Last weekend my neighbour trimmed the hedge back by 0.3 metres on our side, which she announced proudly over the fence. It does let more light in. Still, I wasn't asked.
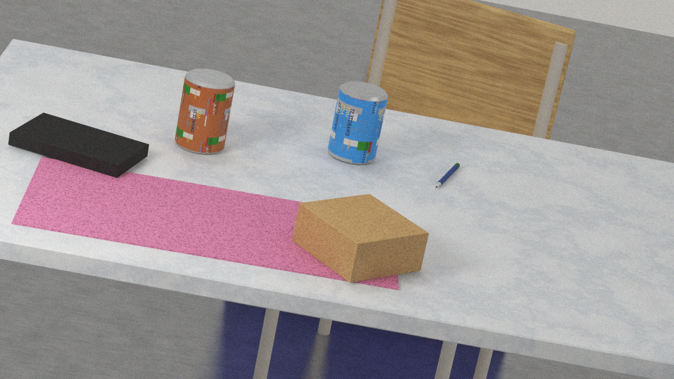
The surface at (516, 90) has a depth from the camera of 3.6 metres.
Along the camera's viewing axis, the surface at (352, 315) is 2.2 metres out.
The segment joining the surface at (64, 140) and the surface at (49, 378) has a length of 1.3 metres.
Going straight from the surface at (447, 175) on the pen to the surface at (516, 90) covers 1.1 metres.
